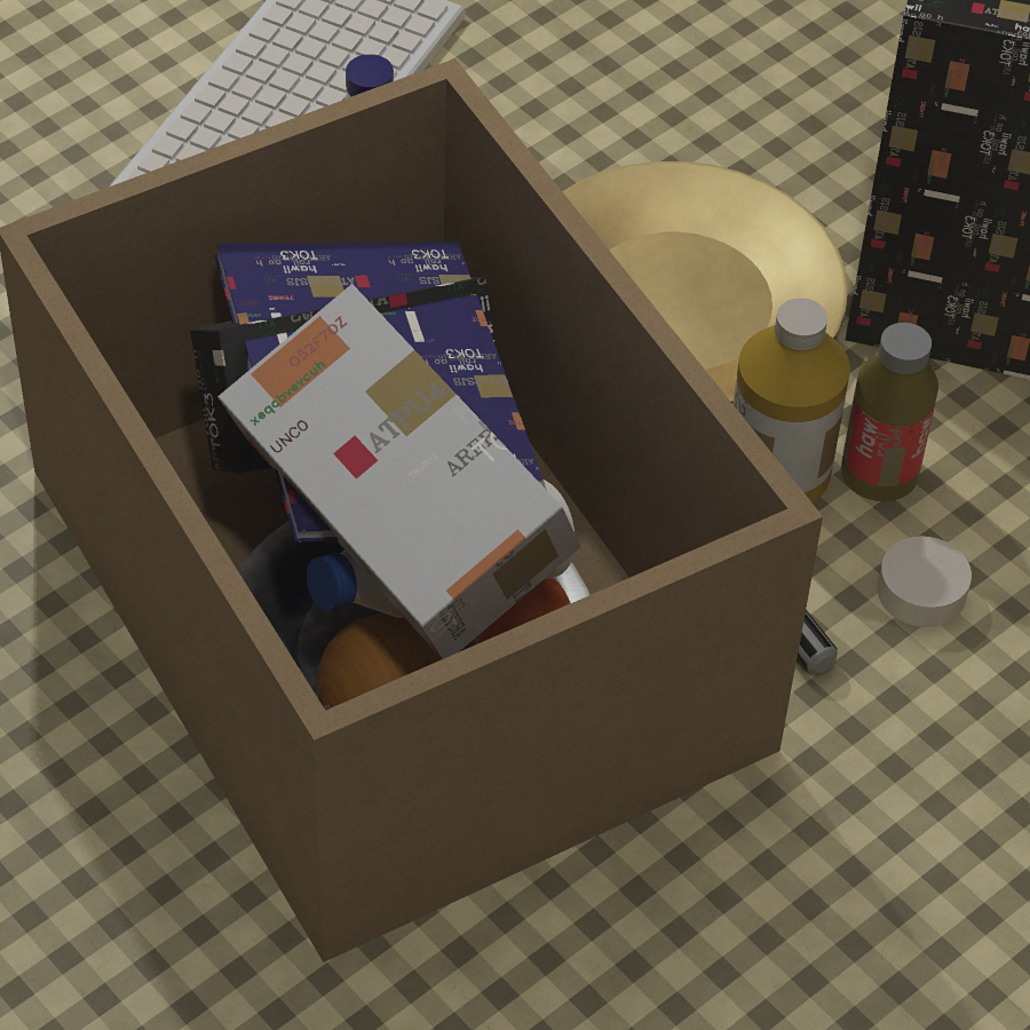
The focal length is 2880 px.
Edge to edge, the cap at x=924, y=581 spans 0.05 meters.
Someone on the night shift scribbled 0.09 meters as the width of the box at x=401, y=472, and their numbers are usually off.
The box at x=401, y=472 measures 0.1 meters across.
